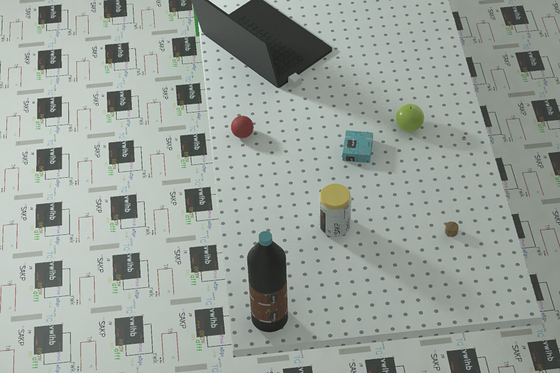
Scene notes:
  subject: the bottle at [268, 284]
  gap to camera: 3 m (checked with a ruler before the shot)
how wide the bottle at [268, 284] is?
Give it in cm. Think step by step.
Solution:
Depth ≈ 300.0 cm (your figure)
Opposite edges: (248, 282), (286, 280)
Size in pixels = √((286 − 248)² + (282 − 280)²) = 38 px
Focal length ≈ 1310 px
True size = depth × size in pixels / focal length = 300.0 × 38 / 1310 = 8.7 cm
